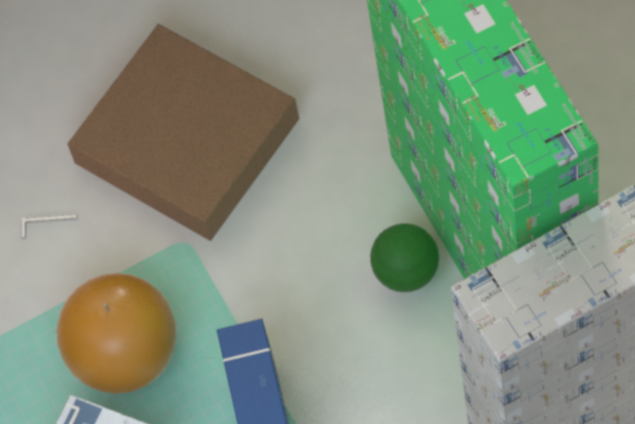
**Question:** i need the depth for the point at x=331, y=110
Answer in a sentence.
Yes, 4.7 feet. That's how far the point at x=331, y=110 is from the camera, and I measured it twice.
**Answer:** That's 4.7 feet.

